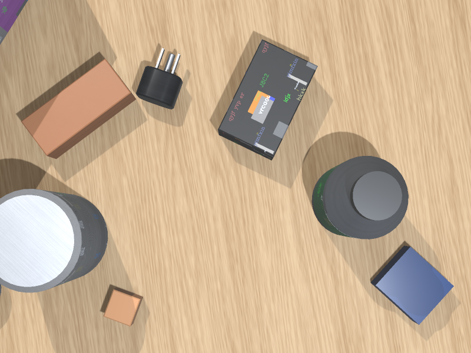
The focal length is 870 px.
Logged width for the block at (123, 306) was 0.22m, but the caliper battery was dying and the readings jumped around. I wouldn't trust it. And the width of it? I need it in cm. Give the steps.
Distance ≈ 64.9 cm
Endpoints: (109, 301), (137, 312)
Size in pixels = √((137 − 109)² + (312 − 301)²) = 30 px
True size = distance × size in pixels / focal length = 64.9 × 30 / 870 = 2.2 cm
